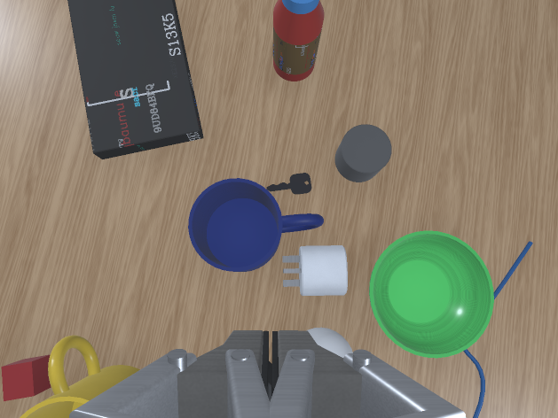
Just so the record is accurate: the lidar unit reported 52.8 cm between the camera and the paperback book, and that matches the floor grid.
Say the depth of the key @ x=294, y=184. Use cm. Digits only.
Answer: 40.4
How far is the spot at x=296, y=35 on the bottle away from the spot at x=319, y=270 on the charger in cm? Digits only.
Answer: 19.8
